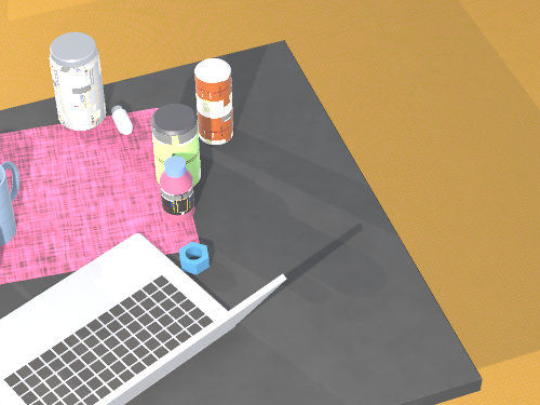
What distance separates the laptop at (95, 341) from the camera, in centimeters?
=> 186
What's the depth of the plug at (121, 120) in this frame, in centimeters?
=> 213
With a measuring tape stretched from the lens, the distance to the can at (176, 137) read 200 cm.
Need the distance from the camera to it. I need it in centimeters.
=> 200
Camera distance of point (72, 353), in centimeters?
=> 186
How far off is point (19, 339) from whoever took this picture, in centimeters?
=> 188
